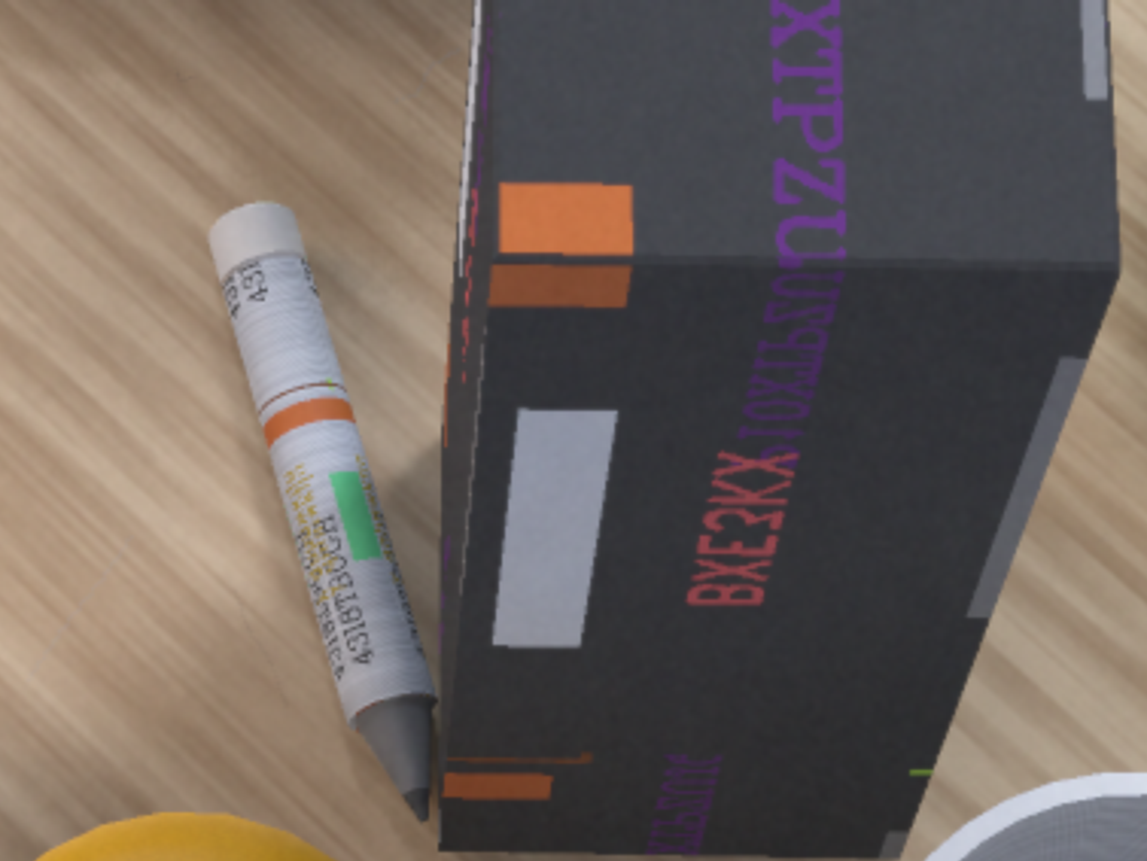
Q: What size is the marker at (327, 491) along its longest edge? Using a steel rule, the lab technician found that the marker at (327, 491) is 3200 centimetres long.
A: That 3200 centimetres doesn't fit this picture. I'd estimate 10.3 centimetres.
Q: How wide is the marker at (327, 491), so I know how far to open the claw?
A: I'd say 1.4 centimetres.
